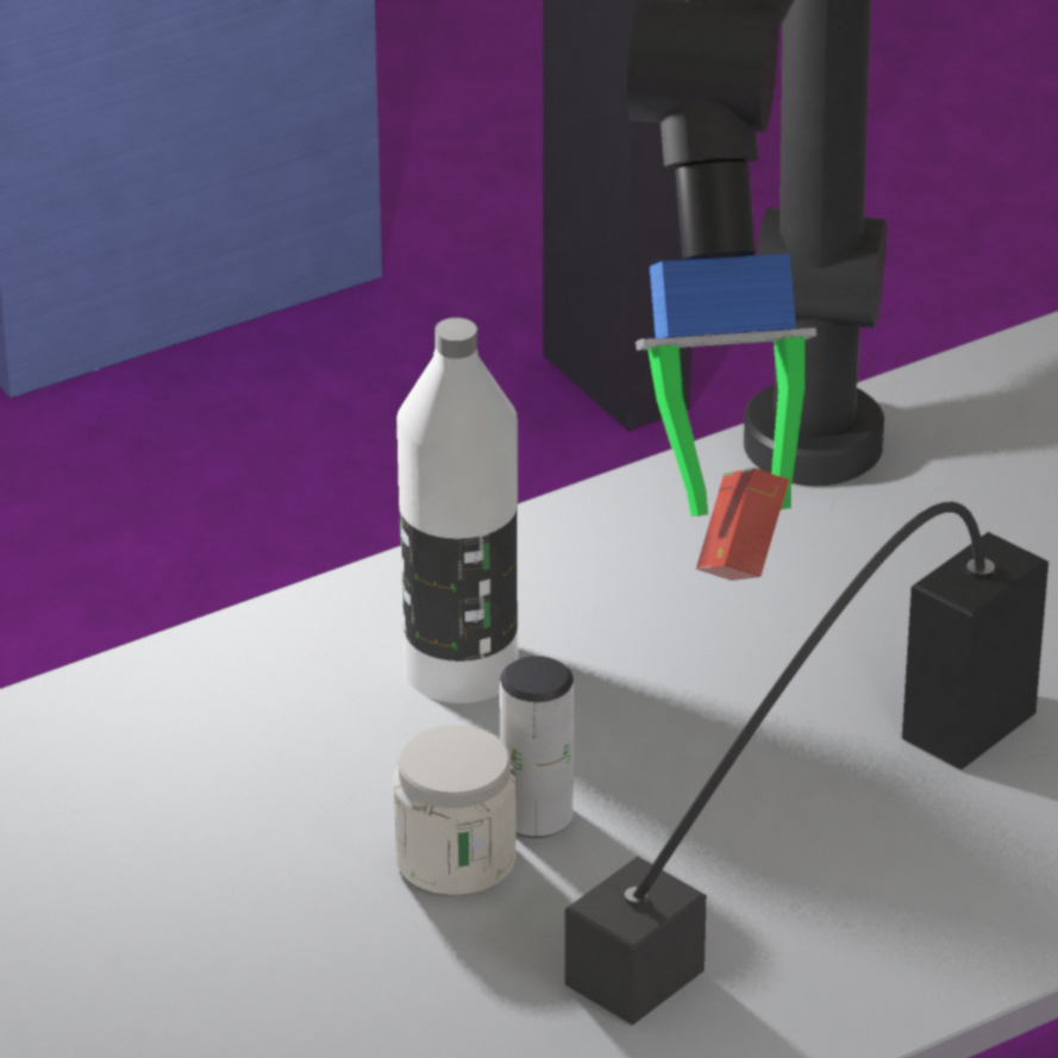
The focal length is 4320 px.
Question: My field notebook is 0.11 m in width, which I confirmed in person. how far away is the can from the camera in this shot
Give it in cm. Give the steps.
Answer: Actual size: about 4.8 cm
Endpoints: (506, 746), (573, 746)
Apparent size = 573 - 506 = 67 px
Depth = focal length * actual size / apparent size = 4320 * 4.8 / 67 = 309.5 cm
